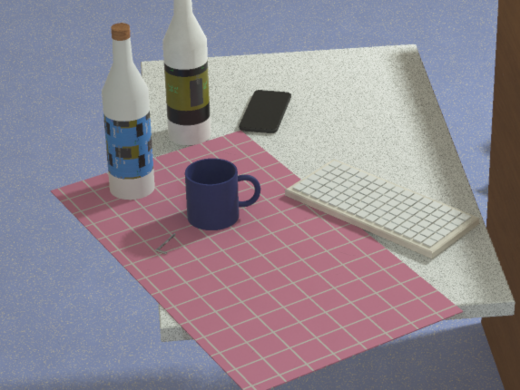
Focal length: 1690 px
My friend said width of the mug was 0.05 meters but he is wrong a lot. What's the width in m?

around 0.12 meters

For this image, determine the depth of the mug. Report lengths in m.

around 2.69 meters

